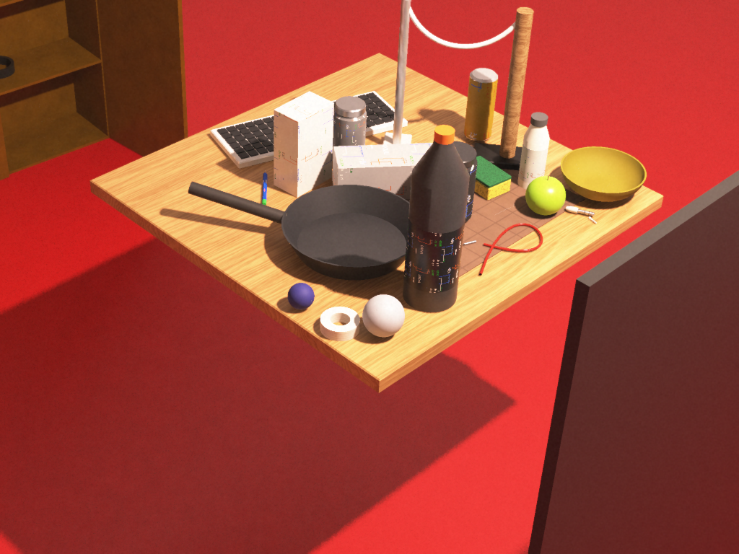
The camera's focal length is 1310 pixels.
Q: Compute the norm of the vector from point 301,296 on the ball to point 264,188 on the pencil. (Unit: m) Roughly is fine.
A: 0.4 meters
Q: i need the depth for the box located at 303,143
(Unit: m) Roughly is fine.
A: 2.3 meters
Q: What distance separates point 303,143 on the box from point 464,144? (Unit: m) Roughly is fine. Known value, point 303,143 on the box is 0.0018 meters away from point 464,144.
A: About 0.3 meters, going by the photo. Is 0.0018 meters a typo?
